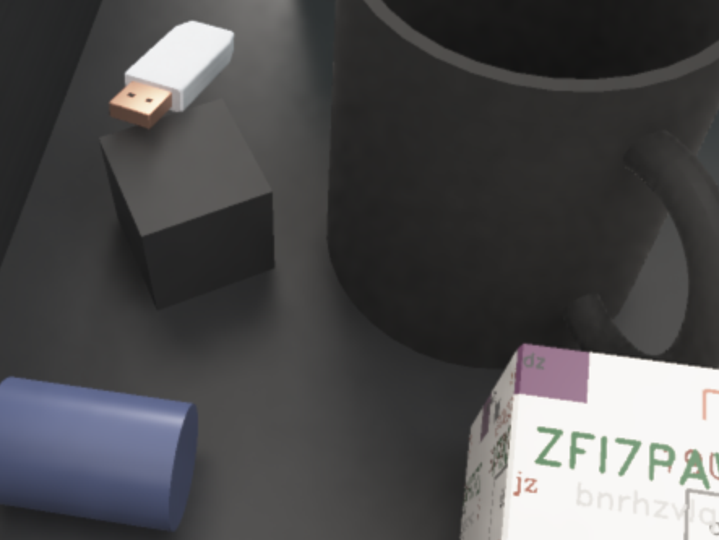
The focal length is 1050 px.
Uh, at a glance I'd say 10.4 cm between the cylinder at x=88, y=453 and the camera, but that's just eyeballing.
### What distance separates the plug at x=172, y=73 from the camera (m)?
Roughly 0.274 meters.

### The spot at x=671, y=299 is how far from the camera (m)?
Roughly 0.29 meters.

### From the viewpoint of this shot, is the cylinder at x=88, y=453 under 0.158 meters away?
No.

